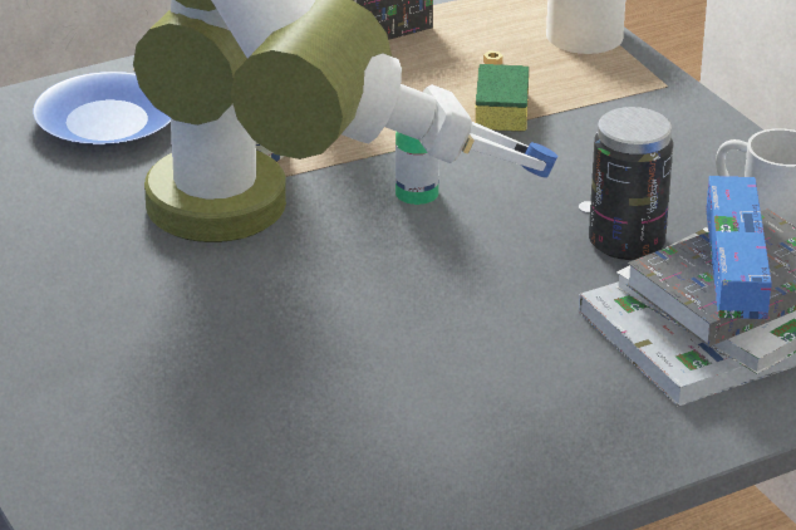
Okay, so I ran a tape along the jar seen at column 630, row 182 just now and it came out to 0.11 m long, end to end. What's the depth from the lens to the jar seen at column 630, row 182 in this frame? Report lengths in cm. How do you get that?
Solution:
Real span ≈ 11.0 cm (as stated)
Edges: (626, 259), (636, 107)
Apparent span = √((636 - 626)² + (259 - 107)²) = 152 px
Focal length ≈ 2310 px
Depth = focal length × real span / apparent span = 2310 × 11.0 / 152 = 167.2 cm
